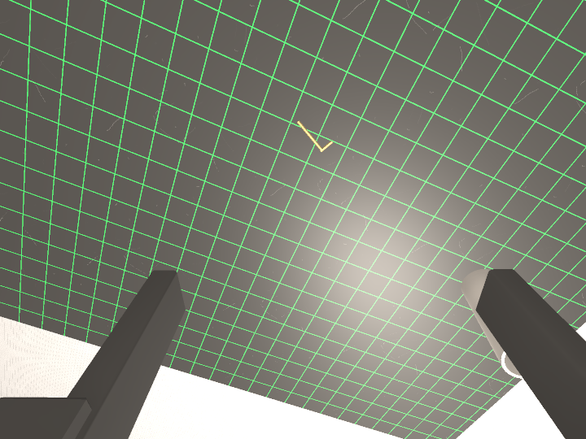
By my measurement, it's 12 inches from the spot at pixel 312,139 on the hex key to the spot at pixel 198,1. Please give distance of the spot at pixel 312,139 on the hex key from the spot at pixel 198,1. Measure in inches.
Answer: 12
